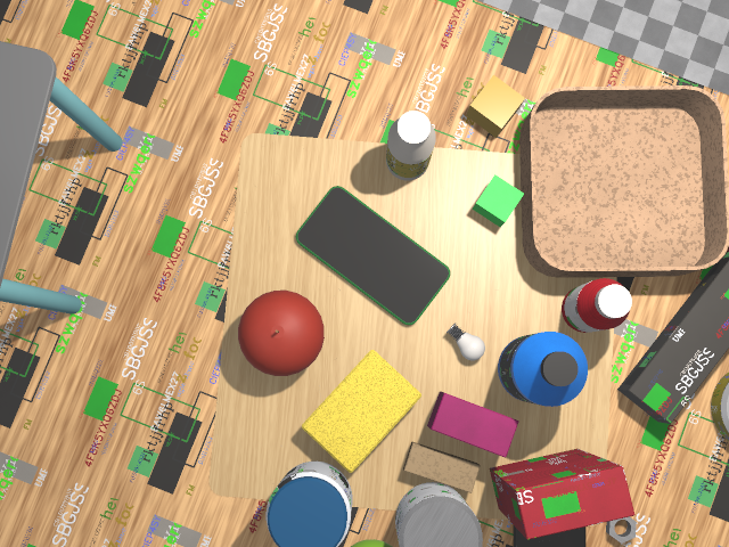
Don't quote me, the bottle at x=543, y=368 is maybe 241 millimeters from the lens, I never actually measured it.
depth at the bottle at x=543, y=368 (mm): 802
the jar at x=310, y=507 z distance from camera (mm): 812
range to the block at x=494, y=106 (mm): 934
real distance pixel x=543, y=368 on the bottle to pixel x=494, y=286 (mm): 168
